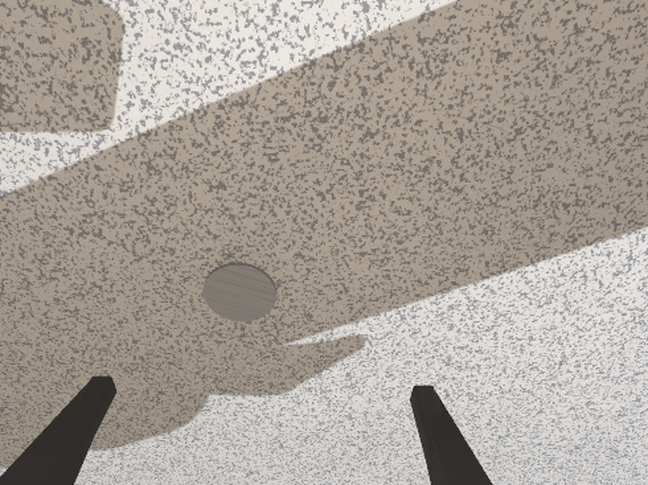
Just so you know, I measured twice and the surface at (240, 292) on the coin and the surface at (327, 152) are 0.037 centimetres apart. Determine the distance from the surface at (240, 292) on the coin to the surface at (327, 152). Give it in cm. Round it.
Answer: That 0.037 centimetres doesn't fit this picture. I'd estimate 6 centimetres.
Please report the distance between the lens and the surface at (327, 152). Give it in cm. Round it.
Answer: roughly 11 centimetres
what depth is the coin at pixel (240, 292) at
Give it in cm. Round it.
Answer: roughly 13 centimetres
